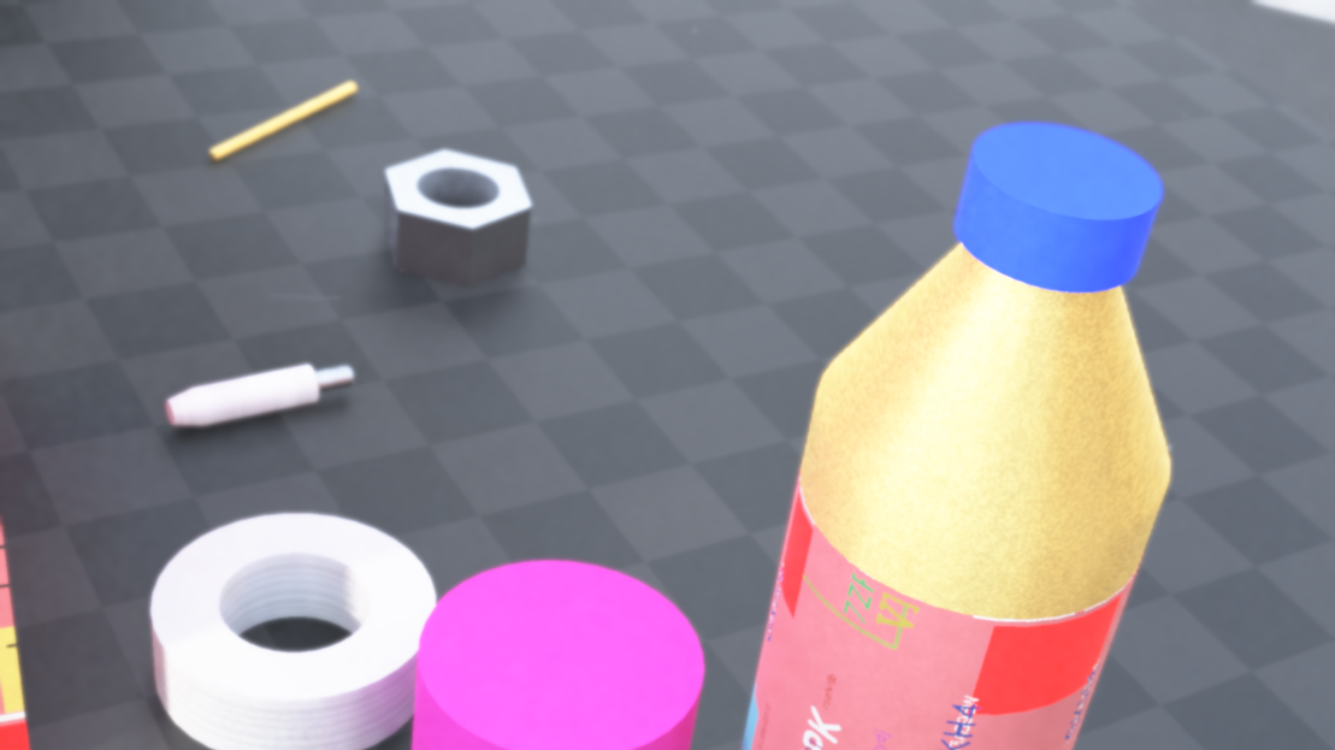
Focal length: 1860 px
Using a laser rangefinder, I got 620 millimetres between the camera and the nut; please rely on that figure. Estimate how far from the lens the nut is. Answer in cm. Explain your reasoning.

Distance from the camera = 62.0 cm, as given
So the depth is 62.0 cm.
